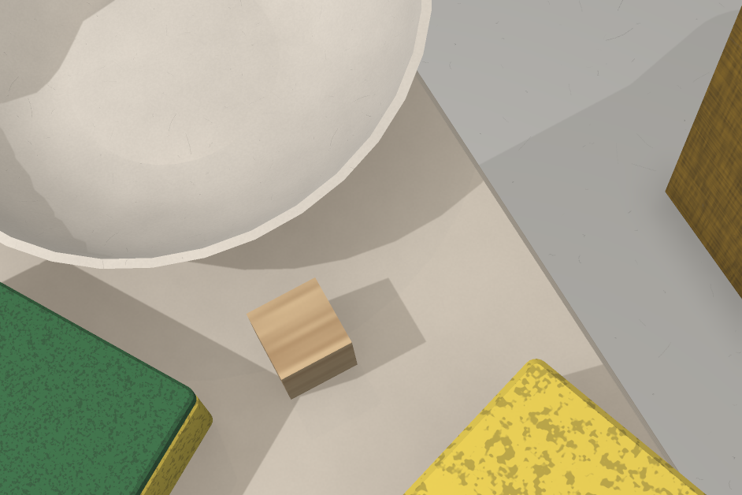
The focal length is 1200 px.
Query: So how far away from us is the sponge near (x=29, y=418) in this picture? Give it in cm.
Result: 34.4 cm.
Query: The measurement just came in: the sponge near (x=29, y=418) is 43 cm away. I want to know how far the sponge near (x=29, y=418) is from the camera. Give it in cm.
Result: 43 cm.
